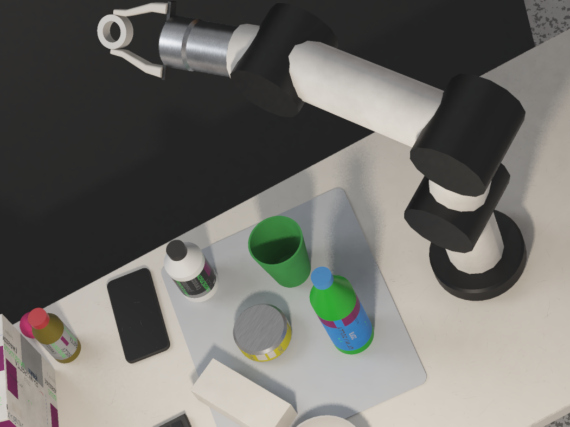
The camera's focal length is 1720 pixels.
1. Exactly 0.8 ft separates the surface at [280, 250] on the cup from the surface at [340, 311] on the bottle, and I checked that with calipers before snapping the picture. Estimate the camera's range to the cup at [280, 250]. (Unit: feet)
8.7 ft
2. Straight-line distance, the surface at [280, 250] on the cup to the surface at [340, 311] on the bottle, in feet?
0.8 ft
